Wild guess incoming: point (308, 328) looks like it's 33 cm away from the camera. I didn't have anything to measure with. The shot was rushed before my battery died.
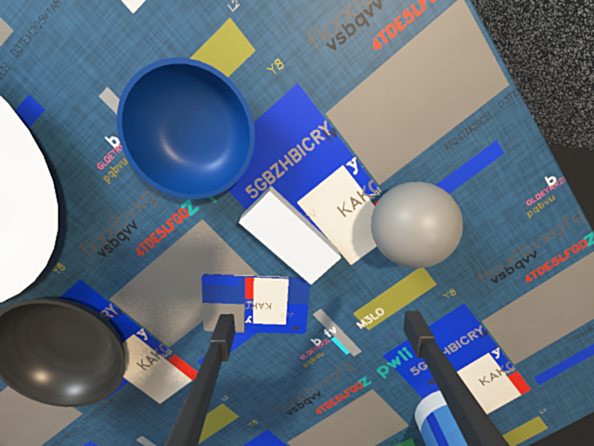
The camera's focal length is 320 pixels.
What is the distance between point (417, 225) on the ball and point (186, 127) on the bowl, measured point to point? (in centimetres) 15.8 centimeters.
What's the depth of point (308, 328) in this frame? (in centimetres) 27.2 centimeters.
